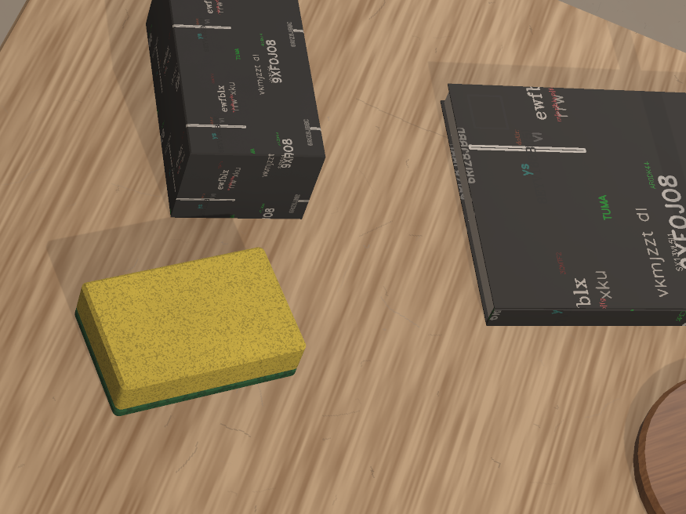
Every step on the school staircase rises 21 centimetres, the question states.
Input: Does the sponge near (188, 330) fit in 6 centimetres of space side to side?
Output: No.
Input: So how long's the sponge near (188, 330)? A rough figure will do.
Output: Maybe 11 centimetres.
